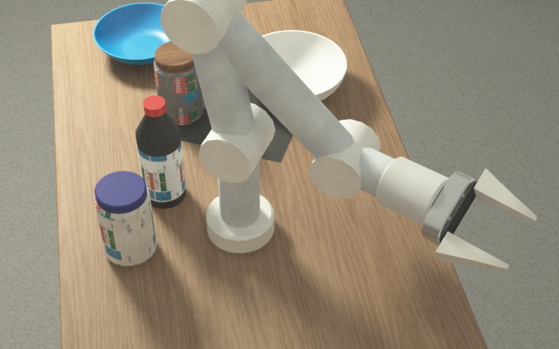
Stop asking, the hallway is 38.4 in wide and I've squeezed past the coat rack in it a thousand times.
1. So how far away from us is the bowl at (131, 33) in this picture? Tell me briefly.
Close to 64.2 in.
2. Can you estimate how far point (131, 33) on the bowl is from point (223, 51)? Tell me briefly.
Somewhere around 23.8 in.
